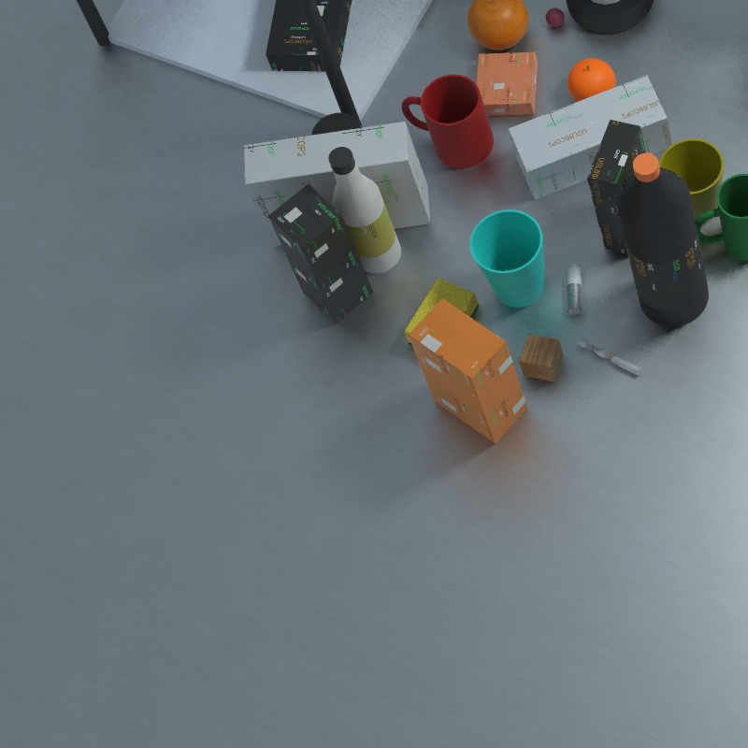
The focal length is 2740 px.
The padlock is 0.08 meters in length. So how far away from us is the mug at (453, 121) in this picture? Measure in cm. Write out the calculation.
Actual span: about 12.2 cm
Edge pixels: (430, 84), (480, 162)
Apparent span = sqrt((480 - 430)^2 + (162 - 84)^2) = 93 px
Distance from the camera = focal length * actual span / apparent span = 2740 * 12.2 / 93 = 359.4 cm
